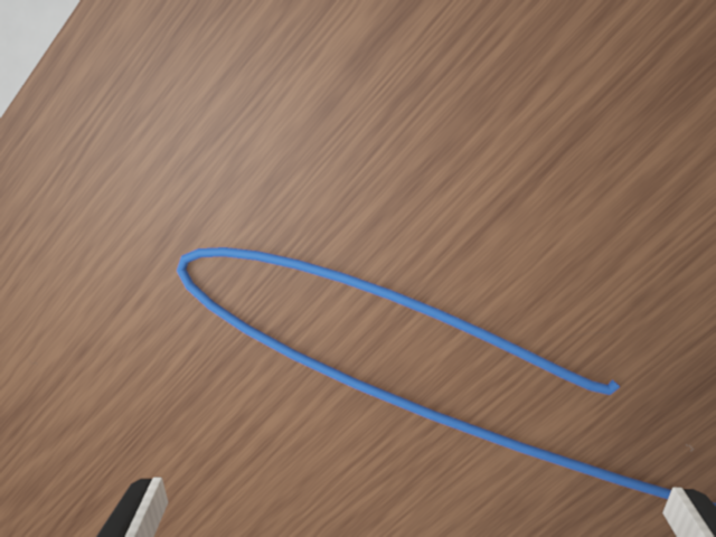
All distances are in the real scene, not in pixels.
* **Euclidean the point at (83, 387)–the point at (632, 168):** 29.1 cm
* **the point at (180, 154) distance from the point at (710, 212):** 23.8 cm
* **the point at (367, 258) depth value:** 23.6 cm
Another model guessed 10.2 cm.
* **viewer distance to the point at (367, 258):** 23.6 cm
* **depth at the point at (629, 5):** 20.3 cm
